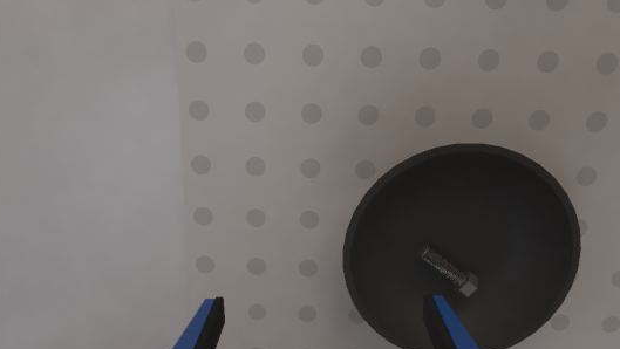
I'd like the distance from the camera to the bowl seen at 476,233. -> ~199 mm.
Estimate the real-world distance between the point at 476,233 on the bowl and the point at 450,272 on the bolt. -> ~20 mm.
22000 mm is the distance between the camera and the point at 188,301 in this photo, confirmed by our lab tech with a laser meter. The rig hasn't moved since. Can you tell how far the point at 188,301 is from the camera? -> About 219 mm, going by the photo. Is 22000 mm a typo?
